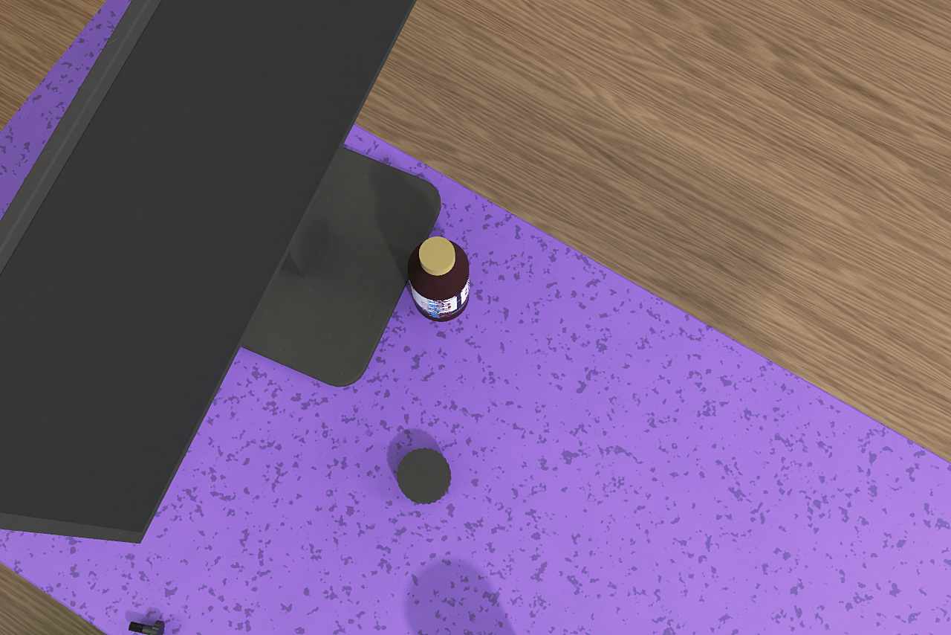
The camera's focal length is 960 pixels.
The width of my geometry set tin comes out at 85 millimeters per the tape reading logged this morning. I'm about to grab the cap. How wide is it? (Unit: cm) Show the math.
Depth ≈ 85.1 cm
Edge pixels: (398, 483), (450, 468)
Span in the image = √((450 - 398)² + (483 - 468)²) = 54 px
Physical span = depth · span in the image / focal length = 85.1 · 54 / 960 = 4.8 cm
